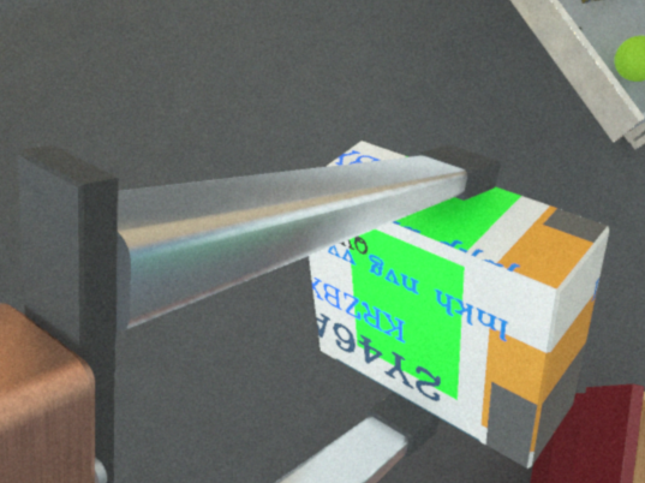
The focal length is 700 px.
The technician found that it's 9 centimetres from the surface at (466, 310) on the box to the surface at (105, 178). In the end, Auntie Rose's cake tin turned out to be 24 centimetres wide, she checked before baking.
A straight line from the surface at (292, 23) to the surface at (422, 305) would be 105 centimetres long.
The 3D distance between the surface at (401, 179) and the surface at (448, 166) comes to 2 centimetres.
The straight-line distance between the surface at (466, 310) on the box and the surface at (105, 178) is 9 centimetres.
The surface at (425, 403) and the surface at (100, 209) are 12 centimetres apart.
